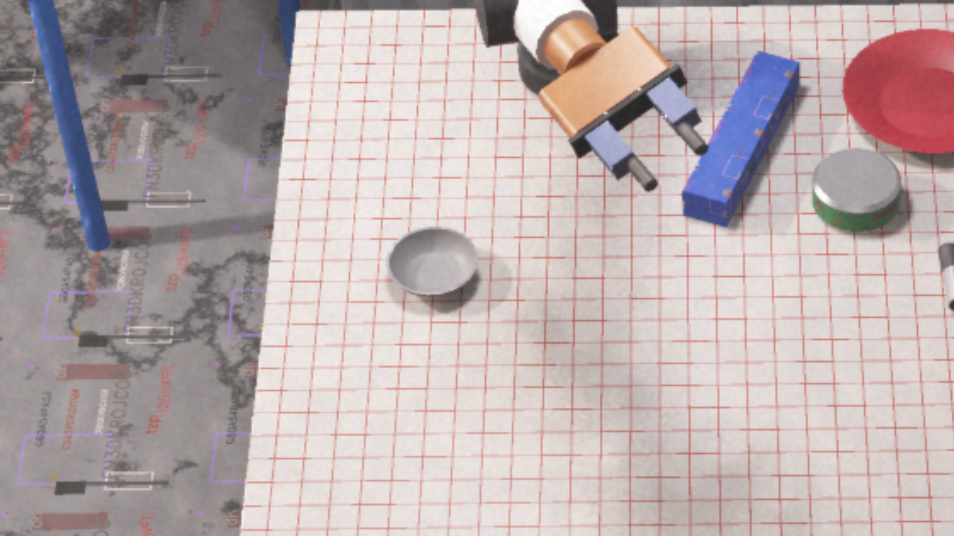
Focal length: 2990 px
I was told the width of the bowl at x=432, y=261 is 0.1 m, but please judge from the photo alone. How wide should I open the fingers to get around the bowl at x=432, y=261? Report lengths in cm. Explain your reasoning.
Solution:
Distance ≈ 281.5 cm
Endpoints: (386, 262), (477, 262)
Size in the image = 477 - 386 = 91 px
True size = distance × size in the image / focal length = 281.5 × 91 / 2990 = 8.6 cm
